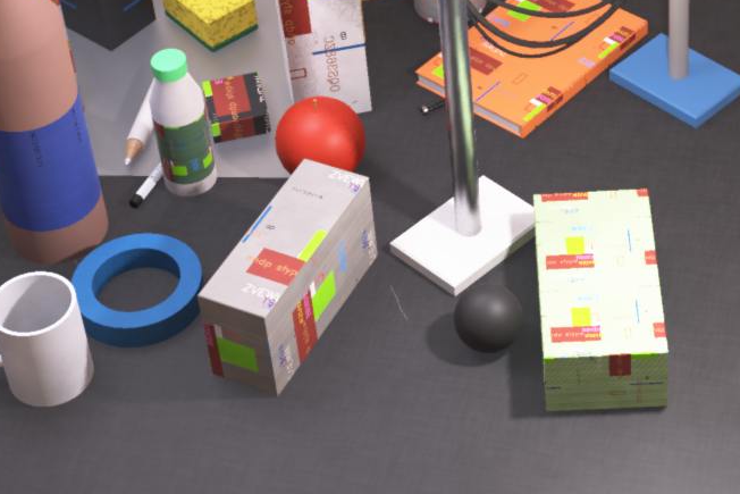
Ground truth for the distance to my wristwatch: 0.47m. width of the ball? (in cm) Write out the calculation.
Distance from the camera ≈ 168.0 cm
Edge pixels: (453, 317), (522, 317)
Size in the image = 522 − 453 = 69 px
Focal length ≈ 2090 px
Real size = distance from the camera × size in the image ÷ focal length = 168.0 × 69 ÷ 2090 = 5.5 cm
